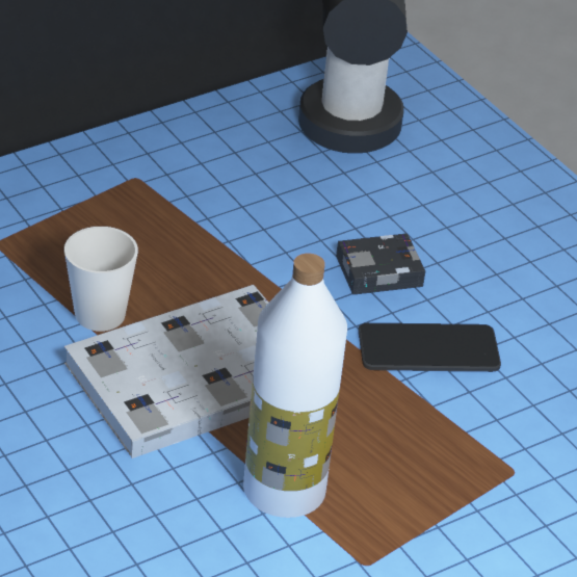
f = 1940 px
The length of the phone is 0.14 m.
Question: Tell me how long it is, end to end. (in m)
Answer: 0.14

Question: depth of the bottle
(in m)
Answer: 1.7

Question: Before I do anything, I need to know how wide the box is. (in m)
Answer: 0.08

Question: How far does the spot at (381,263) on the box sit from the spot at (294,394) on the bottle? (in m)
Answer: 0.39

